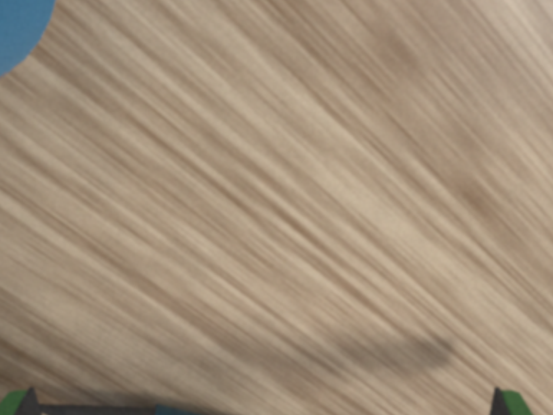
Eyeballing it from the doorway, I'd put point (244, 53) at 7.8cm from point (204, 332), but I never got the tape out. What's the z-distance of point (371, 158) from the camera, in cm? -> Approximately 12cm.
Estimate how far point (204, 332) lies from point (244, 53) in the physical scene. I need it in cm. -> Close to 6.8cm.
